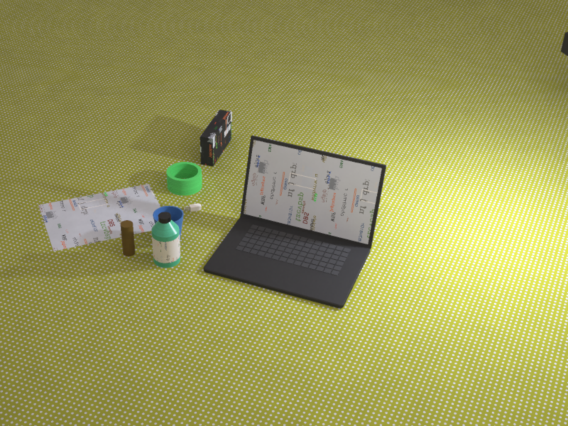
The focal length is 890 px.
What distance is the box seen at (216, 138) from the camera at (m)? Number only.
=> 2.48
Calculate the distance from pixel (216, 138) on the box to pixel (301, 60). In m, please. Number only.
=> 0.72
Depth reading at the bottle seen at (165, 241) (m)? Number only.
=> 2.09
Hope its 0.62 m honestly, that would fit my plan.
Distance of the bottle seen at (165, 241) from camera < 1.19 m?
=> no
